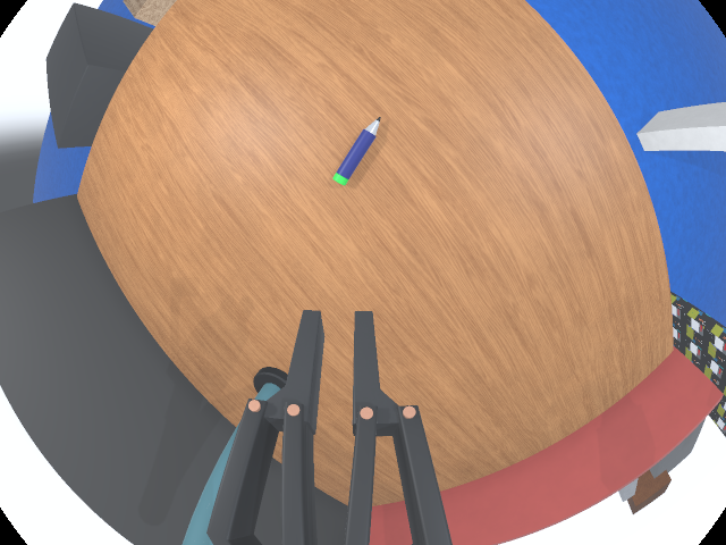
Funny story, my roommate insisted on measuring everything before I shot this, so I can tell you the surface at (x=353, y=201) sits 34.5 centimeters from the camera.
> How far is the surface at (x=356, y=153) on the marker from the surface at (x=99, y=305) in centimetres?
The Euclidean distance from the surface at (x=356, y=153) on the marker to the surface at (x=99, y=305) measures 67.8 centimeters.
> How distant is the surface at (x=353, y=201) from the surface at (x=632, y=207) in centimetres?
Between the surface at (x=632, y=207) and the surface at (x=353, y=201), the distance is 44.7 centimeters.
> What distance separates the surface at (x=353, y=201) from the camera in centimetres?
The z-distance from the camera to the surface at (x=353, y=201) is 34.5 centimeters.
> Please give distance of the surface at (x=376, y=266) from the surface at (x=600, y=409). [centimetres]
Taking depth into account, the surface at (x=376, y=266) and the surface at (x=600, y=409) are 60.8 centimeters apart.
